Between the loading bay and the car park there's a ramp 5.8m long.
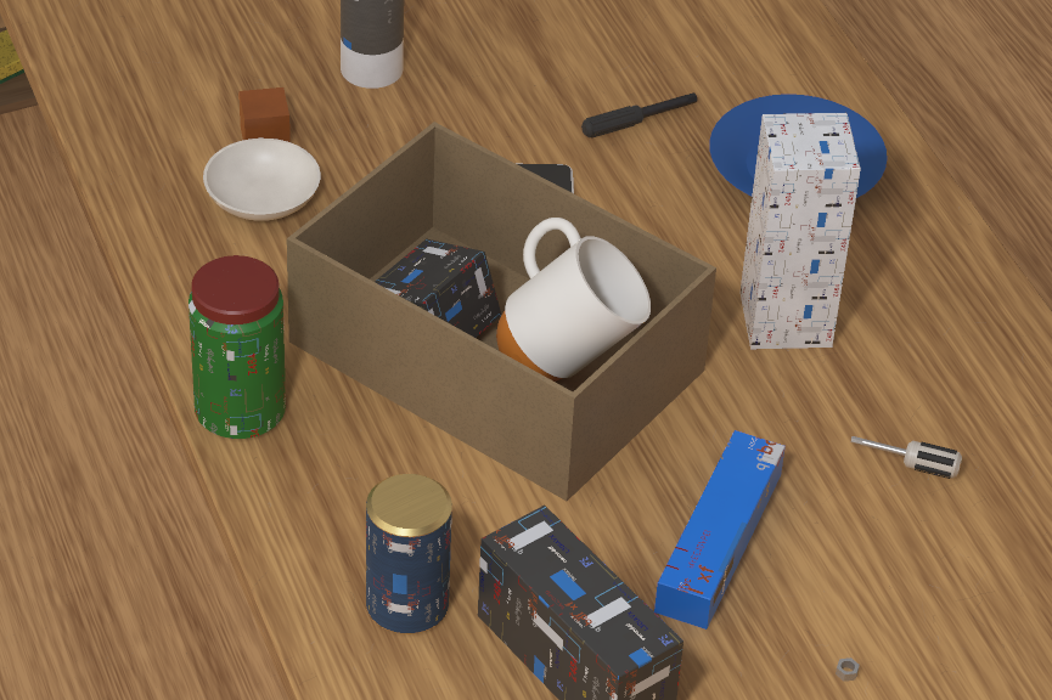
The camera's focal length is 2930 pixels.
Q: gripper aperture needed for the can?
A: about 0.06m
